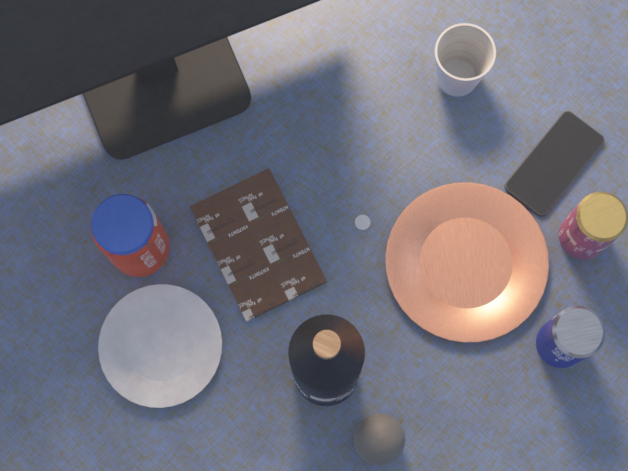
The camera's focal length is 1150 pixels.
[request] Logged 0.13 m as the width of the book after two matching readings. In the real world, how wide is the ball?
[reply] about 0.07 m
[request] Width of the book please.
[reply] 0.13 m
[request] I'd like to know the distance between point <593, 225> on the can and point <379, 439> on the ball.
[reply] about 0.41 m
